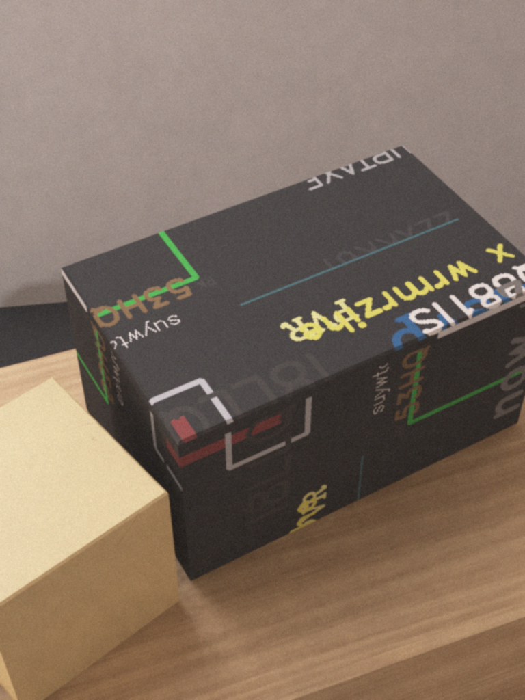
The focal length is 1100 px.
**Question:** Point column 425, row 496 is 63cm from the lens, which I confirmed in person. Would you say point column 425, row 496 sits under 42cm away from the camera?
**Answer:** No

